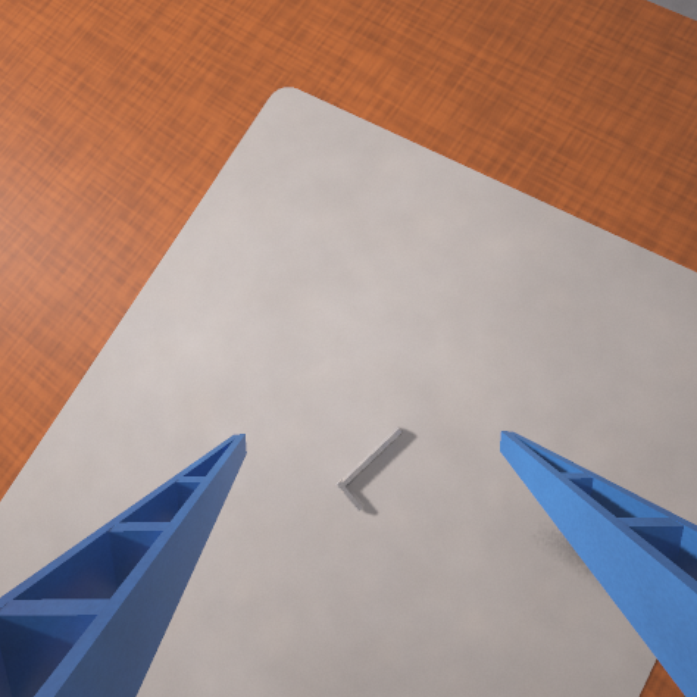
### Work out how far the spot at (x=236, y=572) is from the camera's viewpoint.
17.5 centimetres

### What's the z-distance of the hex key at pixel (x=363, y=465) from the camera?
17.2 centimetres

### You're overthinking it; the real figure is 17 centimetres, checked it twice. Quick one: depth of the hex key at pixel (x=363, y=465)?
17 centimetres

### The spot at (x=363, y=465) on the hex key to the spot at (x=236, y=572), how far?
8.6 centimetres

